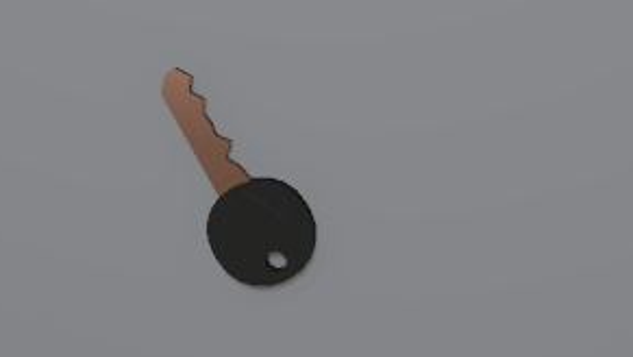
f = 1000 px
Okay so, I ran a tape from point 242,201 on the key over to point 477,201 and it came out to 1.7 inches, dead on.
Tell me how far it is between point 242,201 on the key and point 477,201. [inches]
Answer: 1.7 inches
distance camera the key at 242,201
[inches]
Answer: 7.5 inches
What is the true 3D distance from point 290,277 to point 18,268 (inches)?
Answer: 2.3 inches
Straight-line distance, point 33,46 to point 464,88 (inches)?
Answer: 3.3 inches
